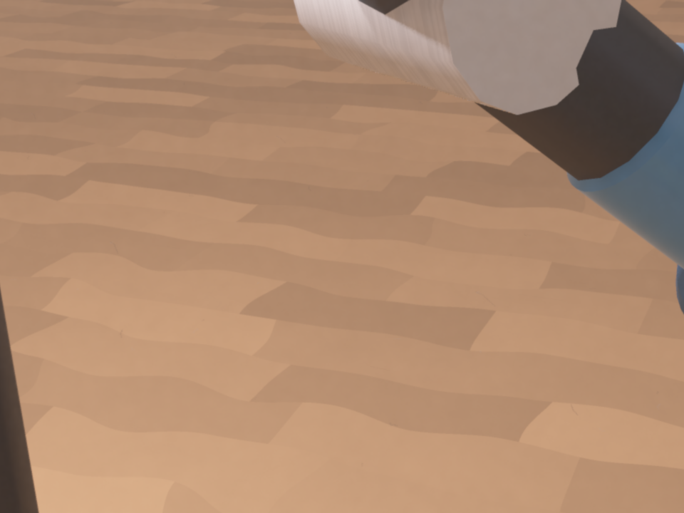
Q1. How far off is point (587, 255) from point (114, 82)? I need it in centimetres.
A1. 79.3 cm

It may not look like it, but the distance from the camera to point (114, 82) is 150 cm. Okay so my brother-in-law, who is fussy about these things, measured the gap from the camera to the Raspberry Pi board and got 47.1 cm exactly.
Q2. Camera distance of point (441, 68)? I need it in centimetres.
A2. 30 cm

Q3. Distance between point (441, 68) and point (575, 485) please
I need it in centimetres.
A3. 37.9 cm

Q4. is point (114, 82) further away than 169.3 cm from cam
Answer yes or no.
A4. No

